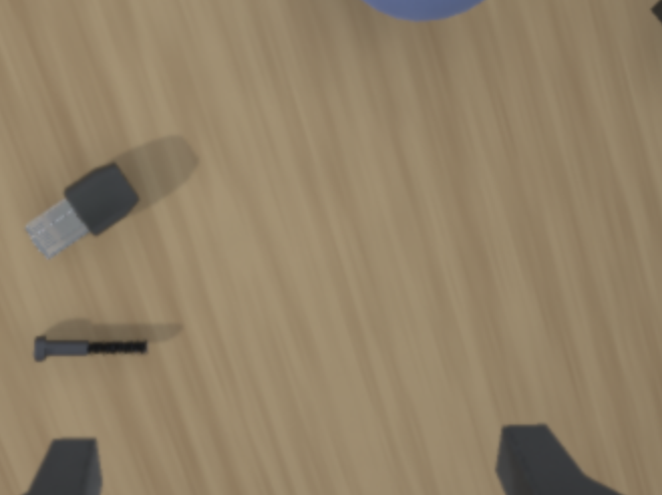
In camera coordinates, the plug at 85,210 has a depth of 21 centimeters.
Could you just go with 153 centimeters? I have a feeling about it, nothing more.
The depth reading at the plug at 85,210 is 21 centimeters.
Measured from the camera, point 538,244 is 27 centimeters away.
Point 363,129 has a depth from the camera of 24 centimeters.
